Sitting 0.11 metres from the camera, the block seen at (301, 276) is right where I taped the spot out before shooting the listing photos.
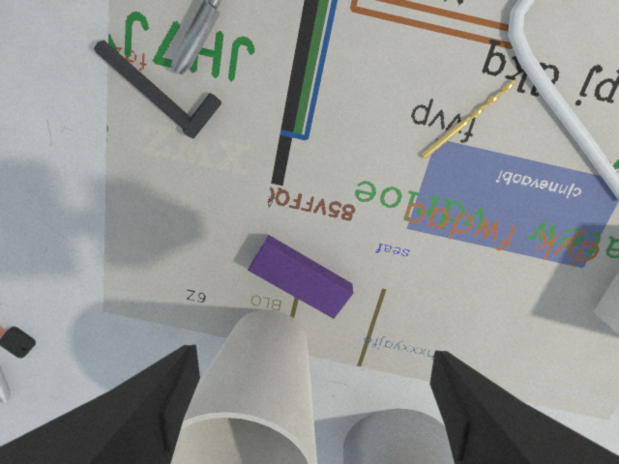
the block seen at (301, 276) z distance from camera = 0.11 metres
